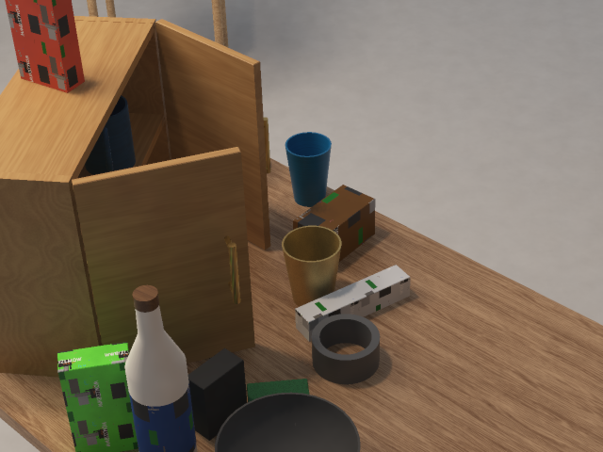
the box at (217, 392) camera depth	1.5m
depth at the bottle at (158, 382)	1.36m
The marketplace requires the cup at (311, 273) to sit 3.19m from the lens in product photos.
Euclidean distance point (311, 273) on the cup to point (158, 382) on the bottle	0.4m
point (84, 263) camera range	1.5m
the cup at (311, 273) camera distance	1.68m
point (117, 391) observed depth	1.45m
